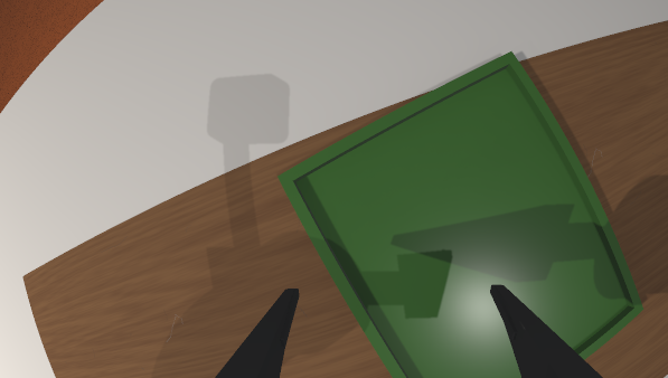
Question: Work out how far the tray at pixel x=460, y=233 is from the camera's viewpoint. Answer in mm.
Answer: 187 mm

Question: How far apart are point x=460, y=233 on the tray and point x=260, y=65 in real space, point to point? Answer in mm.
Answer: 161 mm

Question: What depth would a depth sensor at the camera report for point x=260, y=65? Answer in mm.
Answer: 218 mm

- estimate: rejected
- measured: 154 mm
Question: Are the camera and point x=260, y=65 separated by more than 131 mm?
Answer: yep

